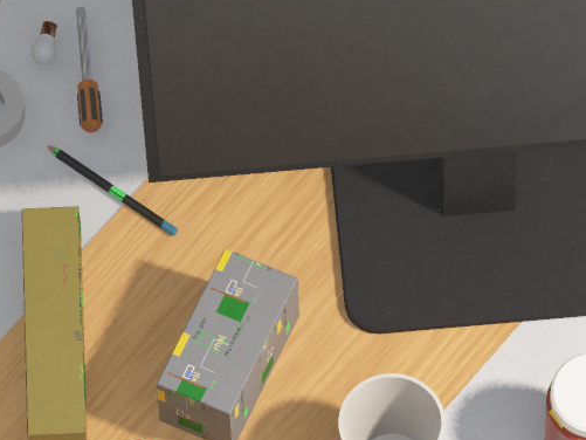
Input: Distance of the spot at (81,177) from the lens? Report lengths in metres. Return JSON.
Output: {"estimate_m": 4.5}
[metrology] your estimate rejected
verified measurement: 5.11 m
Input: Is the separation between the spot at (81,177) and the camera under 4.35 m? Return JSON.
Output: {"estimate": false}
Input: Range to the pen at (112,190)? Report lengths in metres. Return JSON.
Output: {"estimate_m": 5.09}
